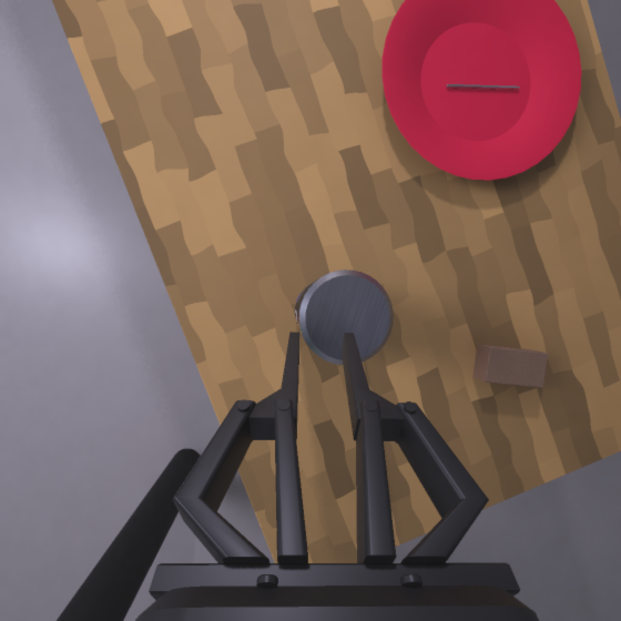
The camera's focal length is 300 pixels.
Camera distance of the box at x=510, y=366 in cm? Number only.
32
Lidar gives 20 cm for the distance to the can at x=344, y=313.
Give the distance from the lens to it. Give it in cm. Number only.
20
